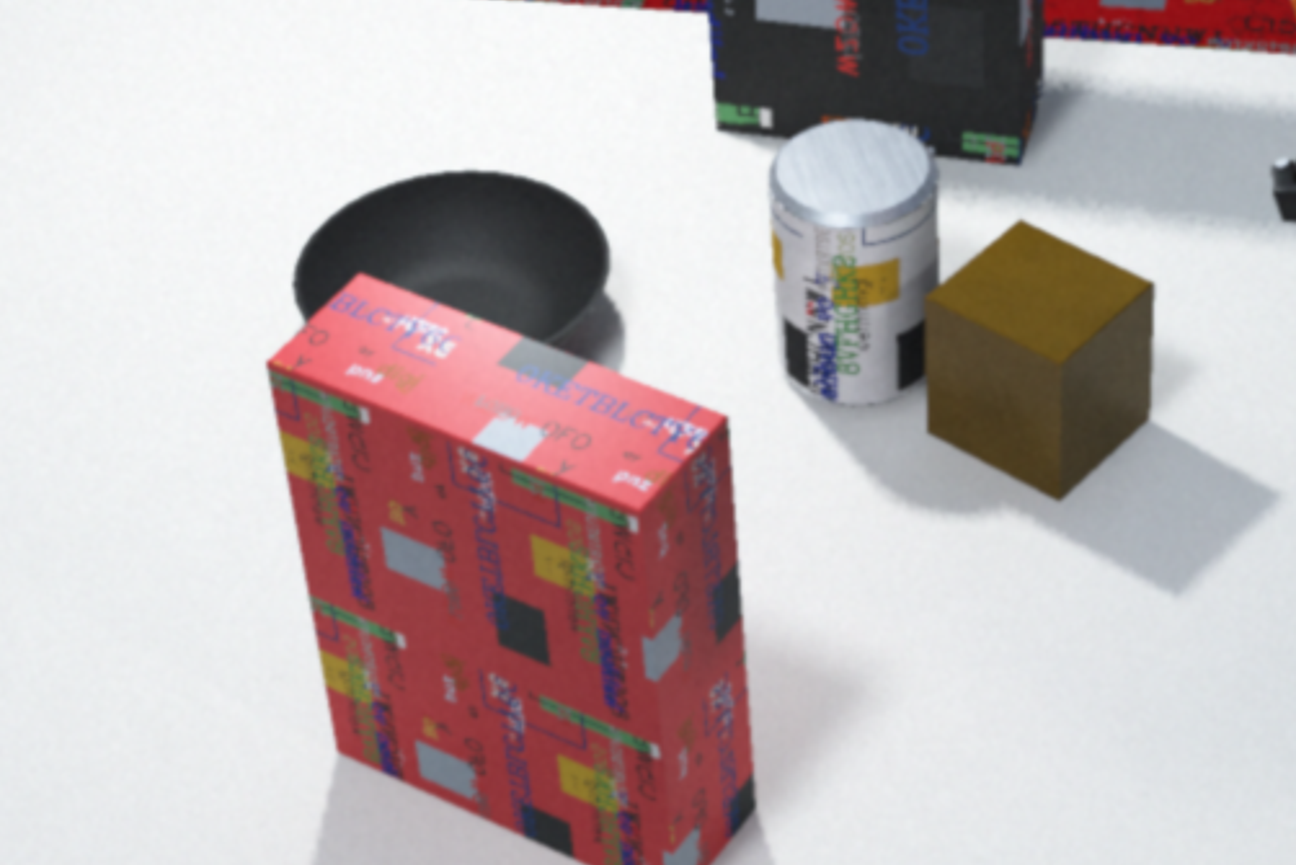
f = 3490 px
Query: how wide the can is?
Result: 0.07 metres
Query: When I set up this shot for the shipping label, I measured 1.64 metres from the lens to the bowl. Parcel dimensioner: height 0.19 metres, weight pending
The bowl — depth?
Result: 1.64 metres
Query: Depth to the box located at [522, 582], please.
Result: 1.27 metres
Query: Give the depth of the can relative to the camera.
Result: 1.5 metres
